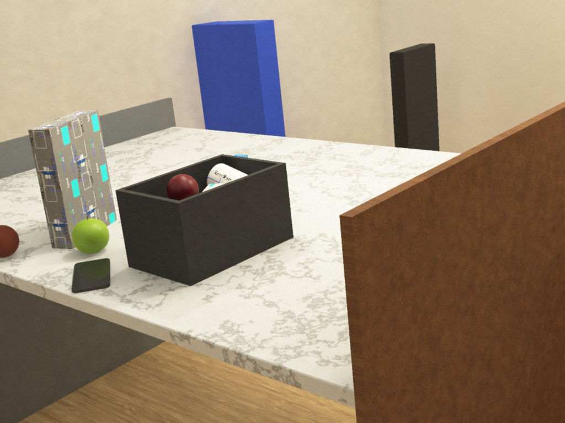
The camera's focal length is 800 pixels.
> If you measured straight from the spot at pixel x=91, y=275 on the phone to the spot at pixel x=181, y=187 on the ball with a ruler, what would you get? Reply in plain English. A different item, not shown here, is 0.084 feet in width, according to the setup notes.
The distance from the spot at pixel x=91, y=275 on the phone to the spot at pixel x=181, y=187 on the ball is 0.8 feet.
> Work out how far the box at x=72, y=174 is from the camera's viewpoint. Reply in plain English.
The depth at the box at x=72, y=174 is 6 feet.
